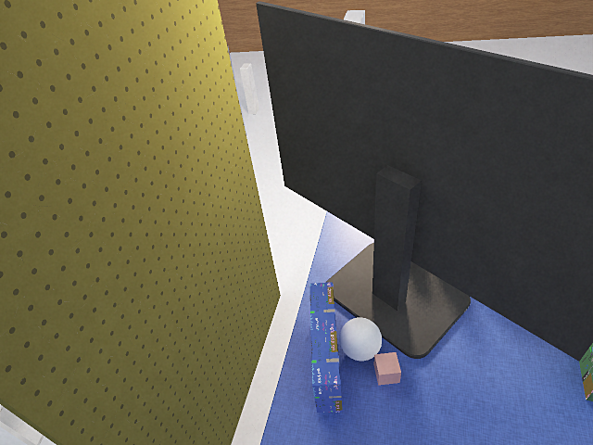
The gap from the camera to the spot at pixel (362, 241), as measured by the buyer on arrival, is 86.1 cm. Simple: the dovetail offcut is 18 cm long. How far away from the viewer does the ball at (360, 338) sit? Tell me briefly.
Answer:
It's 63.1 cm away.
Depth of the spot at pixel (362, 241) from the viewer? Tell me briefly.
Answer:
Depth: 86.1 cm.
